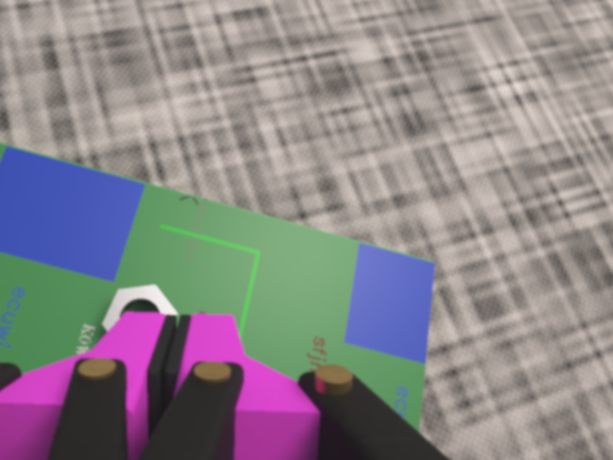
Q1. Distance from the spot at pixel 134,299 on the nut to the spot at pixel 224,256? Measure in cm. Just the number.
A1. 3.5

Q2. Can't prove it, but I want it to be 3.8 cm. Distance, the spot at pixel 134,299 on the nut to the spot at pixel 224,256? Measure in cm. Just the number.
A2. 3.5

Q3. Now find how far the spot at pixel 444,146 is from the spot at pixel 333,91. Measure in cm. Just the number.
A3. 5.1

